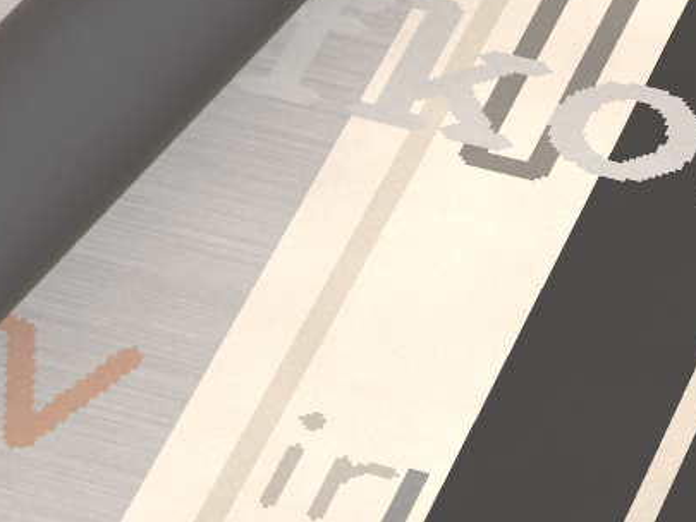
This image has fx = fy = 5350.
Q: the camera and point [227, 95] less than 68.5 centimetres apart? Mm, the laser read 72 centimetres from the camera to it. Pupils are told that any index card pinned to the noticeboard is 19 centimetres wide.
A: no
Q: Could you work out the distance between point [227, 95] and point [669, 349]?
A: 7.6 centimetres
